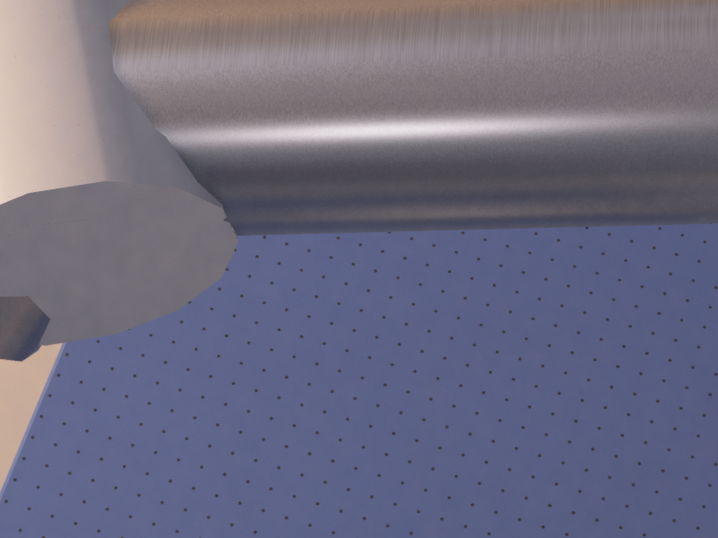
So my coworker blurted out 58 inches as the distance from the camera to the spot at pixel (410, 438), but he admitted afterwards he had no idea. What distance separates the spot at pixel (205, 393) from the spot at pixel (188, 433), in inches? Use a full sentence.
In the real scene, the spot at pixel (205, 393) and the spot at pixel (188, 433) are separated by 0.8 inches, point to point.
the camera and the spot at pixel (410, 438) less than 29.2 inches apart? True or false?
False
